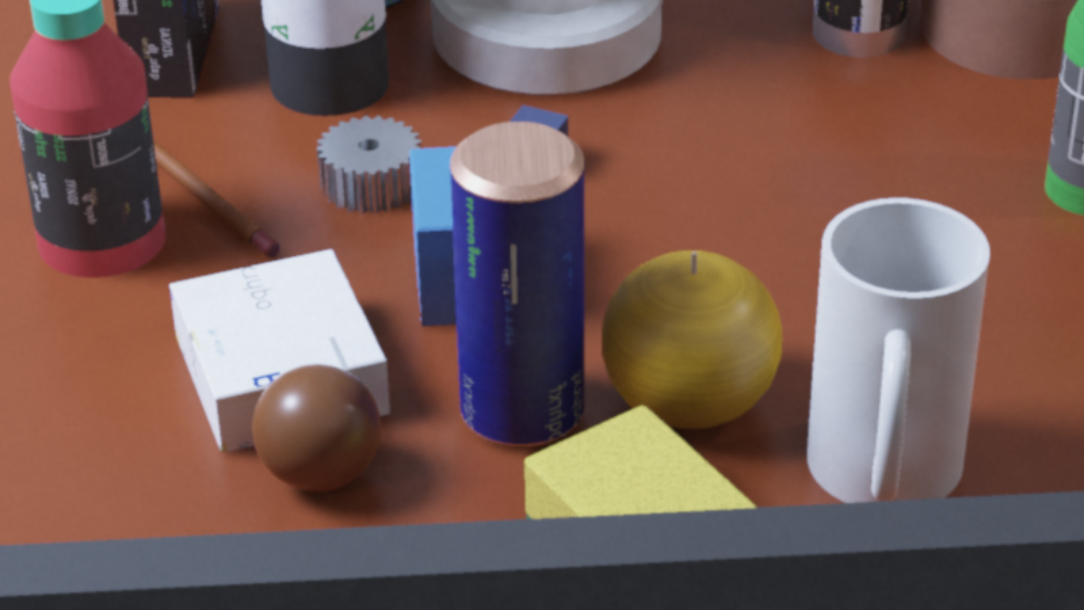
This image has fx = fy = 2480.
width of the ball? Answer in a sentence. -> The span of the ball from edge to edge is 51 mm.
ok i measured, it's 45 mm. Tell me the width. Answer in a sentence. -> In reality, the ball is 45 mm wide.
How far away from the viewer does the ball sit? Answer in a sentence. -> The camera is separated from the ball by 875 mm.
